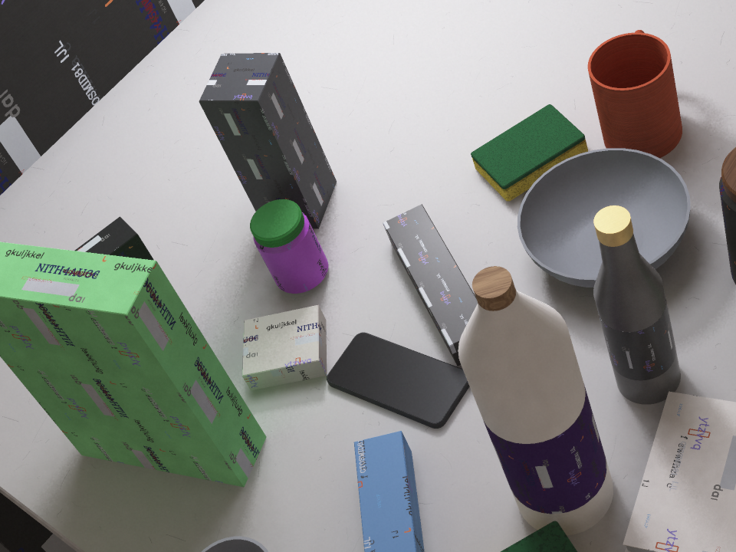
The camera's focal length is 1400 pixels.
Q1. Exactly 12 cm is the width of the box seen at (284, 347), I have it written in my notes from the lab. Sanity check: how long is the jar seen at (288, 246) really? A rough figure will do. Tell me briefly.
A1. It's 14 cm long.

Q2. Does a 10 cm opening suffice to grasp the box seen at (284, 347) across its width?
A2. No

